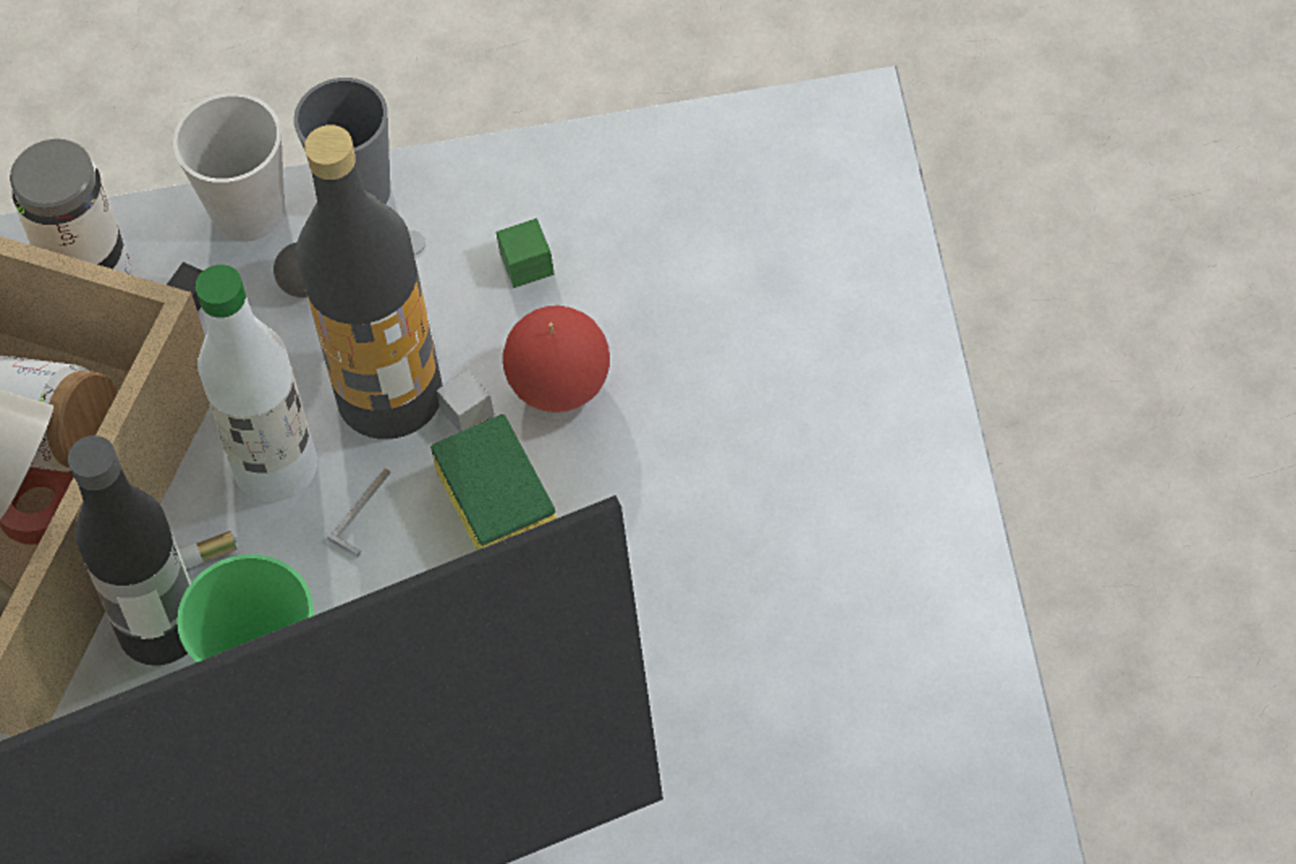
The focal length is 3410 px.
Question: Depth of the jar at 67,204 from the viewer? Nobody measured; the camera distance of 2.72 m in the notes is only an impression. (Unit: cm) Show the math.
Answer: Physical size ≈ 8.8 cm
Edge pixels: (40, 141), (81, 259)
Size in the image = √((81 − 40)² + (259 − 141)²) = 125 px
Distance = focal length × physical size ÷ size in the image = 3410 × 8.8 ÷ 125 = 240.1 cm
